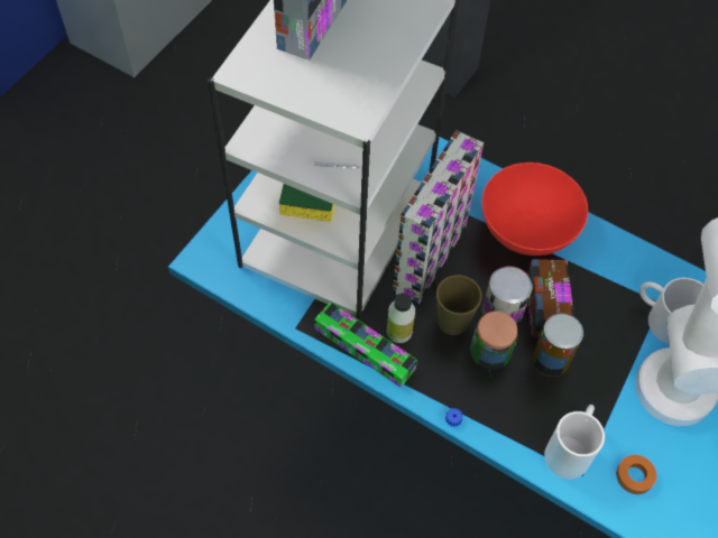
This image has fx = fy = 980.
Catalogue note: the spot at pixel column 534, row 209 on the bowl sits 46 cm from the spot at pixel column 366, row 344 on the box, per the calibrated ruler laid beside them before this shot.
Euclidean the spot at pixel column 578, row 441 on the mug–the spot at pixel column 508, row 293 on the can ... 28 cm.
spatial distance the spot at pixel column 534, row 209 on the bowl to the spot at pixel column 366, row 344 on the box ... 46 cm.
